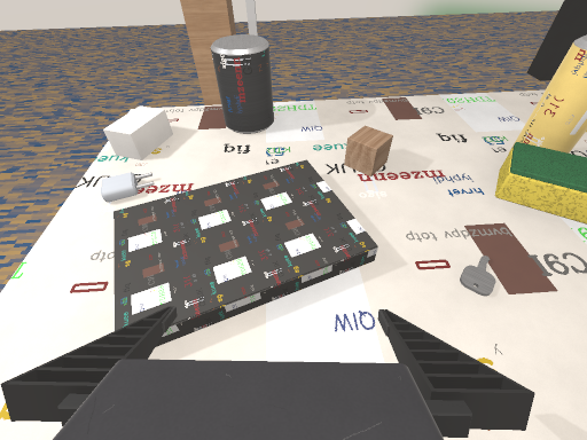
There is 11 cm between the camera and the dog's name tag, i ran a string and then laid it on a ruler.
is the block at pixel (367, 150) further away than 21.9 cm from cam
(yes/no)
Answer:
yes
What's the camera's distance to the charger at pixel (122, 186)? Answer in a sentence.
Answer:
Measured from the camera, the charger at pixel (122, 186) is 32.4 cm away.
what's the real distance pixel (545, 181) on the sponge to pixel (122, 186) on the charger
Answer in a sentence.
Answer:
Going straight from pixel (545, 181) on the sponge to pixel (122, 186) on the charger covers 43.5 cm.
